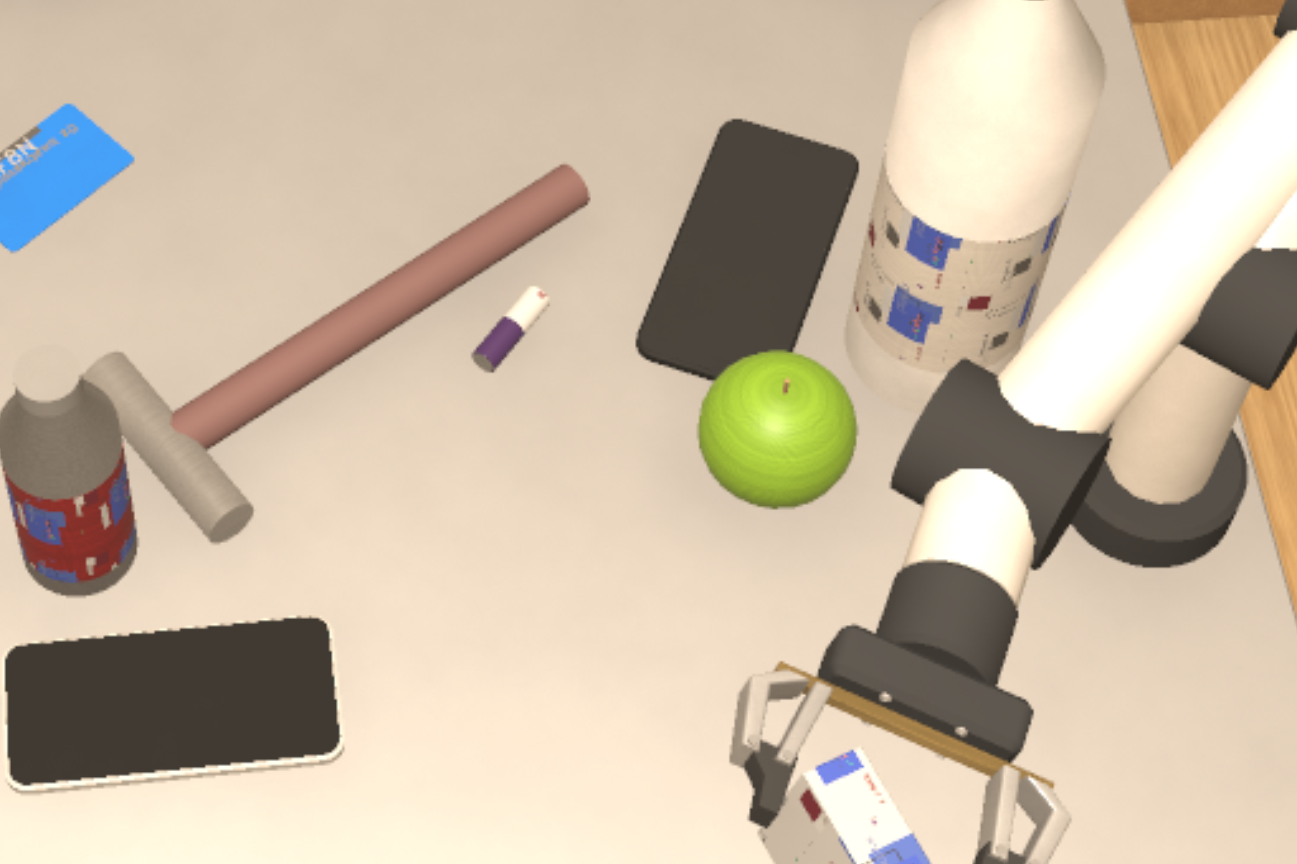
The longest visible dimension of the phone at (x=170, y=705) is 16 centimeters.
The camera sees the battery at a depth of 151 centimeters.
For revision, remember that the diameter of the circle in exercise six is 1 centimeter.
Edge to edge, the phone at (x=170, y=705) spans 7 centimeters.
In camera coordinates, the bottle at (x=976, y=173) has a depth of 133 centimeters.
